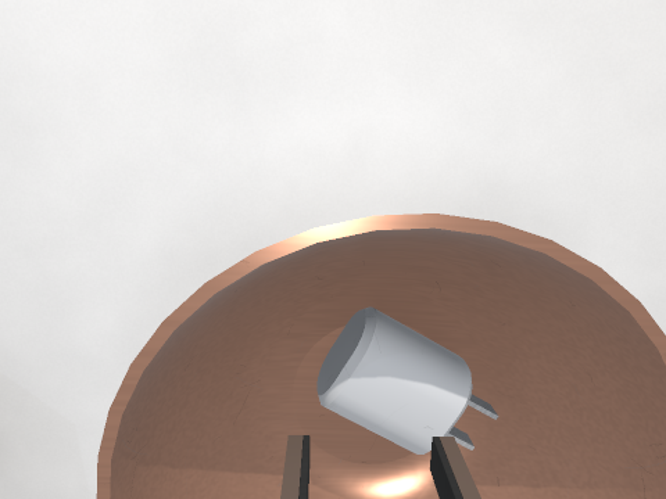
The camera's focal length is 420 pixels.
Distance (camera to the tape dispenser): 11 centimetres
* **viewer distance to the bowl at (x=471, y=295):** 12.9 centimetres
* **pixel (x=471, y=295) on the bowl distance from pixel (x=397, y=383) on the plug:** 3.6 centimetres
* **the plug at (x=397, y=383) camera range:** 11.6 centimetres
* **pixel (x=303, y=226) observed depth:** 13.6 centimetres
